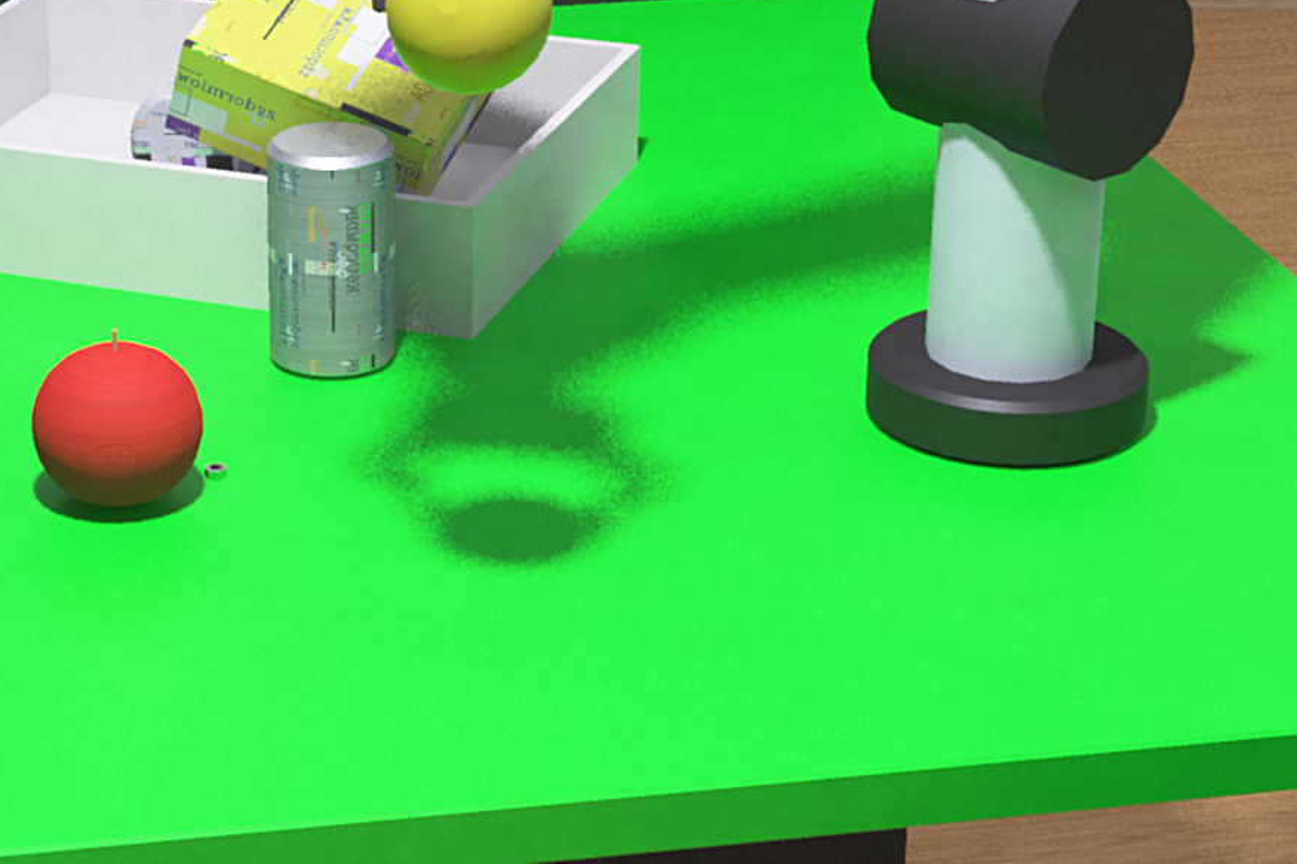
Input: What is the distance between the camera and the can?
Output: Approx. 1.78 meters.
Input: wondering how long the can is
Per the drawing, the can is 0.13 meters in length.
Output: 0.13 meters.
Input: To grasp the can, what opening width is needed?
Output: Approx. 0.06 meters.
